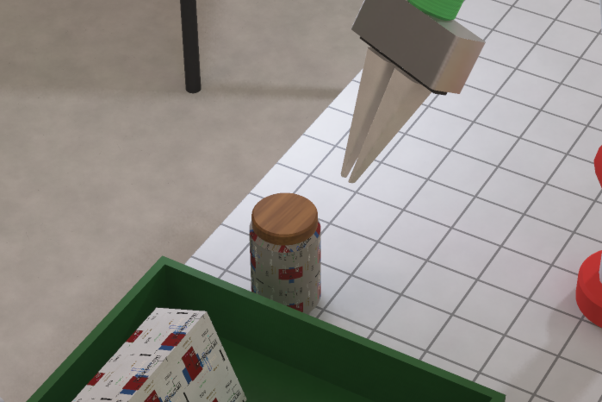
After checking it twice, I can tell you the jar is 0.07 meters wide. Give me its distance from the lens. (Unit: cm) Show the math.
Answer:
True span: about 7.0 cm (given)
Endpoints: (250, 253), (319, 253)
Span in the image = 319 - 250 = 69 px
Focal length: about 1700 px
Depth = focal length * true span / span in the image = 1700 * 7.0 / 69 = 172.5 cm
